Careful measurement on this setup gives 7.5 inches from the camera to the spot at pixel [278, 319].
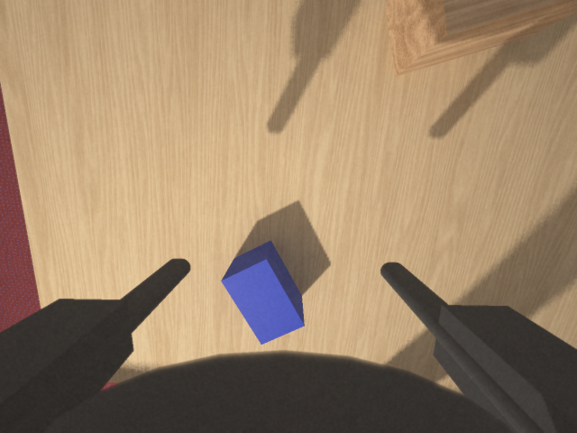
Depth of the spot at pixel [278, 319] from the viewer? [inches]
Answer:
7.5 inches
